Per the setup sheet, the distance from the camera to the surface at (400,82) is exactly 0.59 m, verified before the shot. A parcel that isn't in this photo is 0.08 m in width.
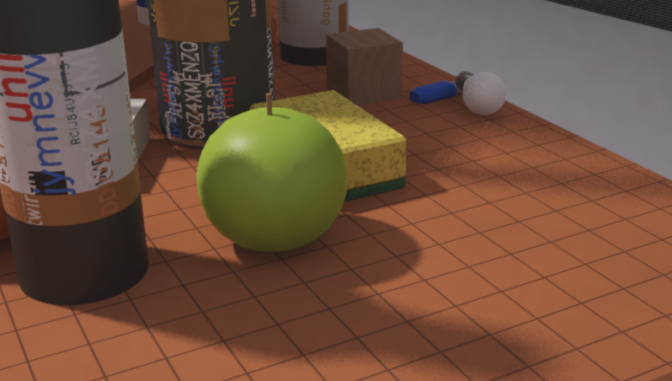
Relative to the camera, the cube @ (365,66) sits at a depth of 0.58 m.
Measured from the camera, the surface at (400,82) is 0.59 m away.
